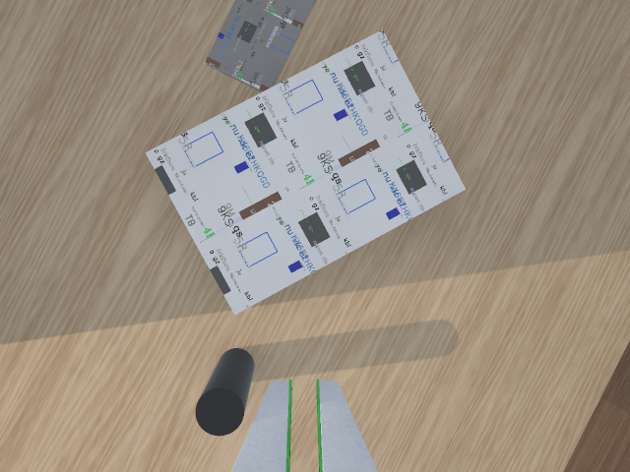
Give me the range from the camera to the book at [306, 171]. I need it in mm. about 281 millimeters
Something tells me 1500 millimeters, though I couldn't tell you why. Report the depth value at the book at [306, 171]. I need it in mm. about 281 millimeters
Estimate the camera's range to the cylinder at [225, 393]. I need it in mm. about 224 millimeters
